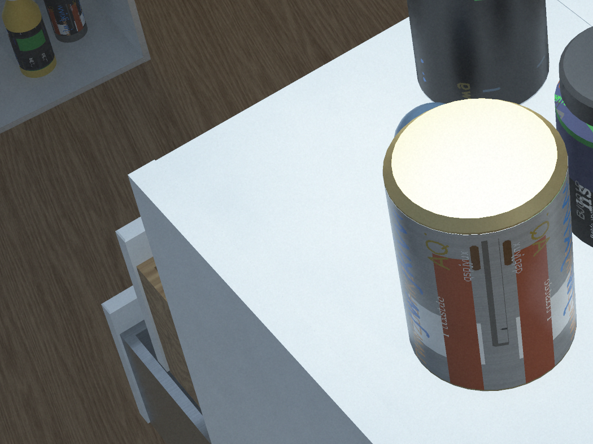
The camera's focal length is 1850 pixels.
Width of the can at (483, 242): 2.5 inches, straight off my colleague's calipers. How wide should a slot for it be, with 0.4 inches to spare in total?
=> That comes to 2.9 inches.
